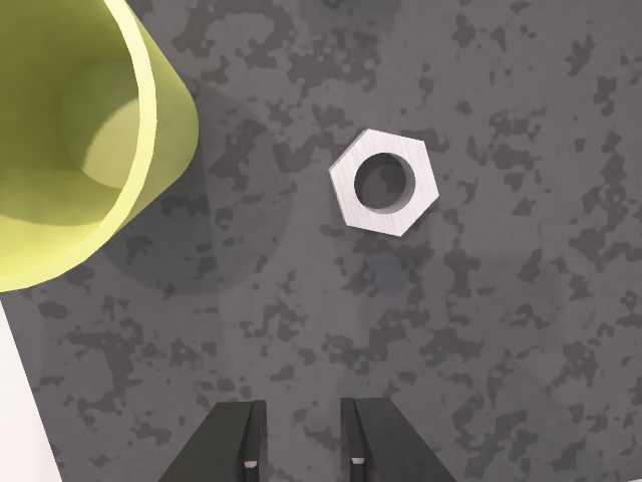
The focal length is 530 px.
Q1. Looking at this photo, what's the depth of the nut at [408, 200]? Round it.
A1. ~0.18 metres

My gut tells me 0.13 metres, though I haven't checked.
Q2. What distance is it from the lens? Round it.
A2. ~0.18 metres

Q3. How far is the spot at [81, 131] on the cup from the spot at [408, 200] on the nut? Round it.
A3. ~0.11 metres

